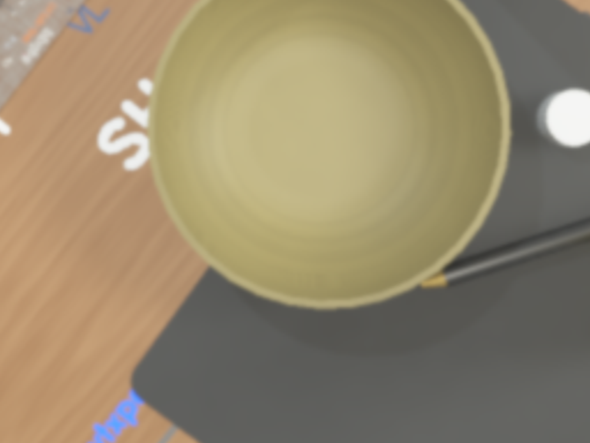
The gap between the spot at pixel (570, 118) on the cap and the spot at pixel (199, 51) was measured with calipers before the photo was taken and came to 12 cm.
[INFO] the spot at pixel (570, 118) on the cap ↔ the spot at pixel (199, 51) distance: 12 cm
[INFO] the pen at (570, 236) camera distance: 26.3 cm
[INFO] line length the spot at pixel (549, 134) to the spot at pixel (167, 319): 14 cm
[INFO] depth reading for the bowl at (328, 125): 25.8 cm
